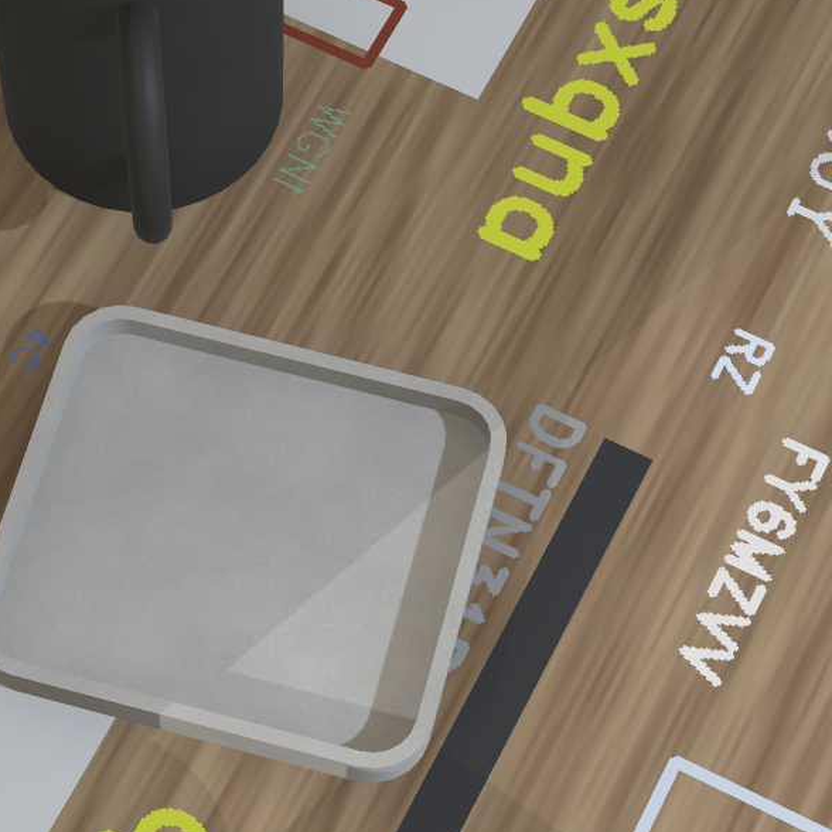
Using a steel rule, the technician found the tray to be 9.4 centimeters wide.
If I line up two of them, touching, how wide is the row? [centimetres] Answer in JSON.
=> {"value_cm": 18.8}
